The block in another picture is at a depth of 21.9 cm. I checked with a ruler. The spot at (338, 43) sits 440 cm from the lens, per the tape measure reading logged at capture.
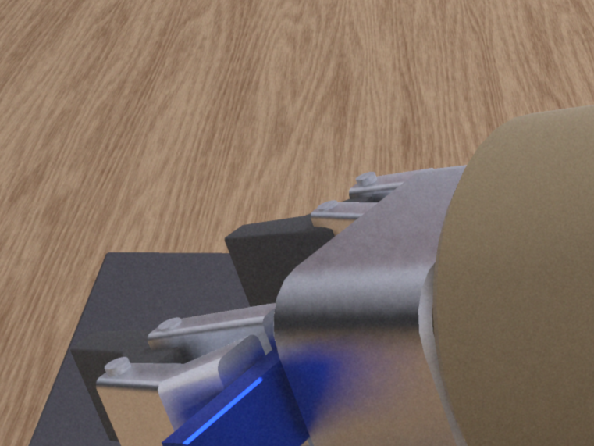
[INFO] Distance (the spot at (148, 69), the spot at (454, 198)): 394.8 cm
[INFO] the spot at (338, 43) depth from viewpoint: 440 cm
